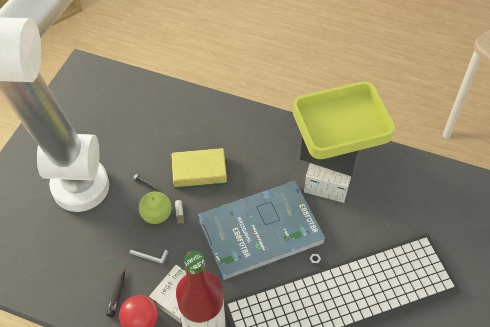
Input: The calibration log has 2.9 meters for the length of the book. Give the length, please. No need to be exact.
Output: It looks closer to 0.2 meters, so I'd double-check that 2.9 meters.
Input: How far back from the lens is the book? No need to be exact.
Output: Close to 1.4 meters.
